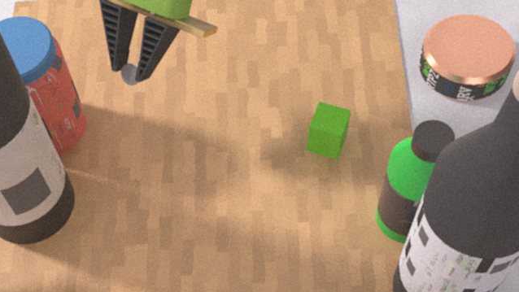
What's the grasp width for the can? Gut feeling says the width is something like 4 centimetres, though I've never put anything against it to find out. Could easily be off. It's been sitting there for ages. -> 8.3 centimetres
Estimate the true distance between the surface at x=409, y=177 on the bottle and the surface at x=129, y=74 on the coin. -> 25.2 centimetres
